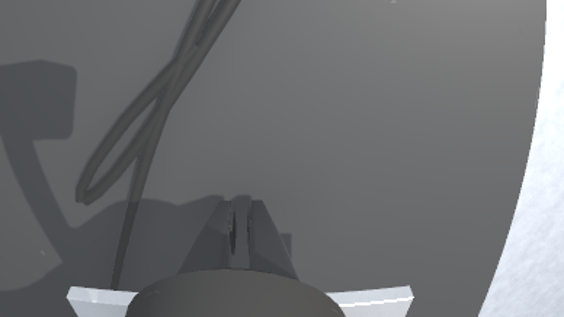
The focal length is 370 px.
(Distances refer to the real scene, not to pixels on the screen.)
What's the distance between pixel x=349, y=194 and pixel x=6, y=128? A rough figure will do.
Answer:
18 cm
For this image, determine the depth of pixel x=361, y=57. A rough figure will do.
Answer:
14 cm
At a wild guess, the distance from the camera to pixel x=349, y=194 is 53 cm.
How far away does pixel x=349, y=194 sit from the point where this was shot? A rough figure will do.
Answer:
17 cm
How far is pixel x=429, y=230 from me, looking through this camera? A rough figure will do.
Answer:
18 cm
